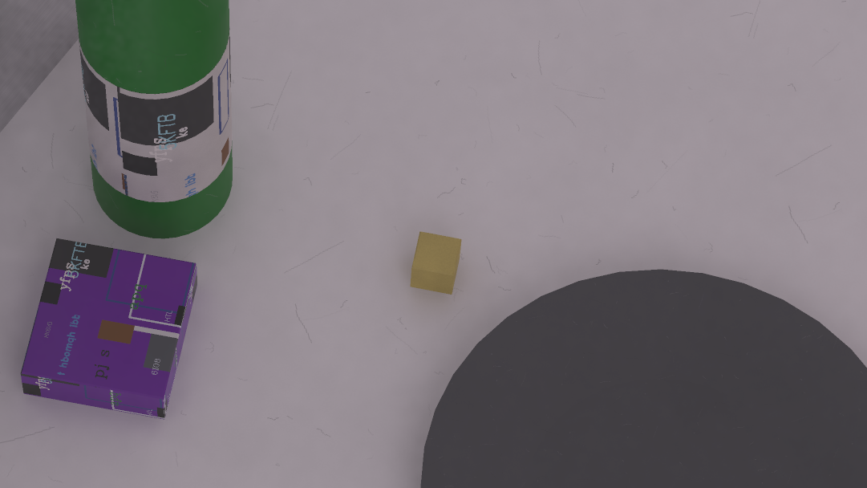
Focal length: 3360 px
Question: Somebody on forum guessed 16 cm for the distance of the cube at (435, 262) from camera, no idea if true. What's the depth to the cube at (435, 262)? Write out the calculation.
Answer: Actual size: about 2.3 cm
Edge pixels: (414, 258), (457, 267)
Apparent size = sqrt((457 - 414)^2 + (267 - 258)^2) = 44 px
Distance from the camera = focal length * actual size / apparent size = 3360 * 2.3 / 44 = 175.6 cm
